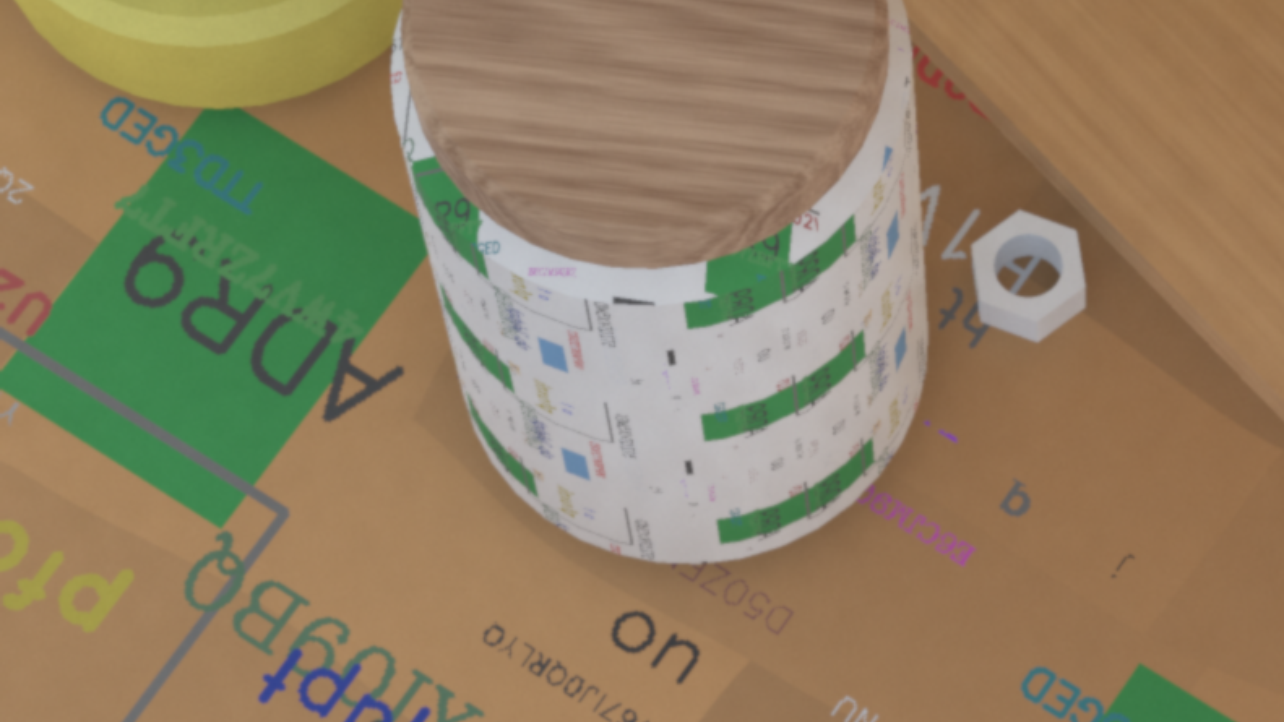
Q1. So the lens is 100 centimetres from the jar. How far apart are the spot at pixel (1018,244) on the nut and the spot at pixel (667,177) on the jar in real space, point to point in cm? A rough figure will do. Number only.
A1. 16

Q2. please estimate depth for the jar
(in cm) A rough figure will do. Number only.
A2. 100

